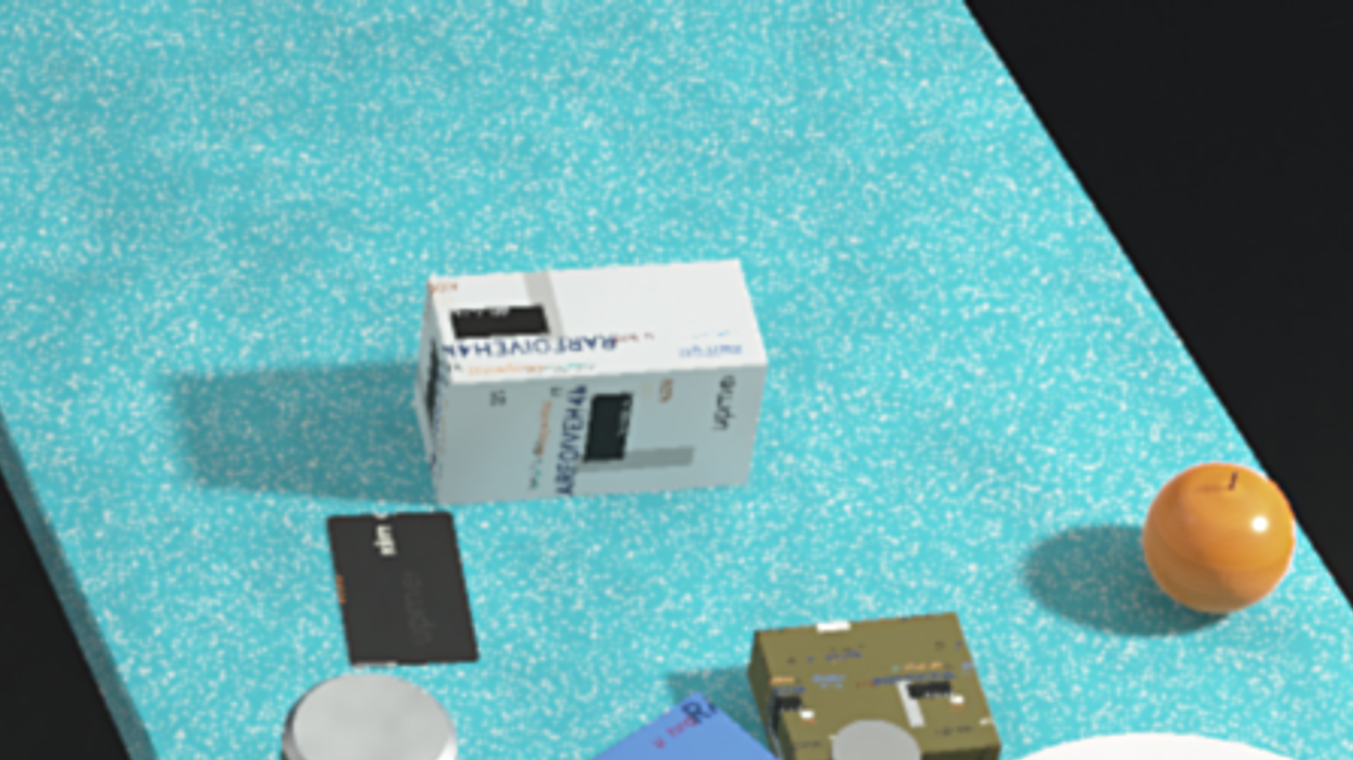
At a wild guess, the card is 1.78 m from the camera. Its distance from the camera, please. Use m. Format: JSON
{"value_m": 2.27}

